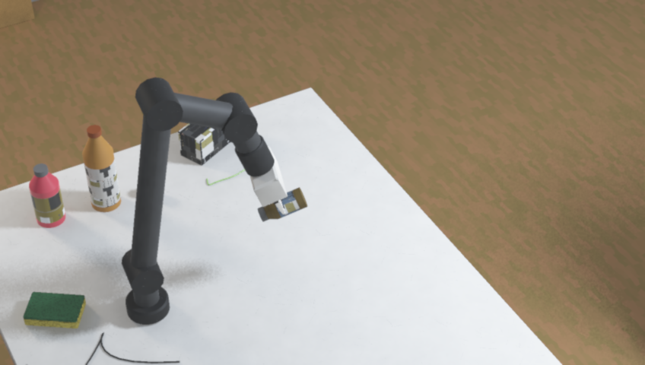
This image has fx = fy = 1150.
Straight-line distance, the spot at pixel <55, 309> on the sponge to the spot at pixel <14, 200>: 0.39 m.
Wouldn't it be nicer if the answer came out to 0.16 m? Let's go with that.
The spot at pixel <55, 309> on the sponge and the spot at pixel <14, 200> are 0.39 m apart.
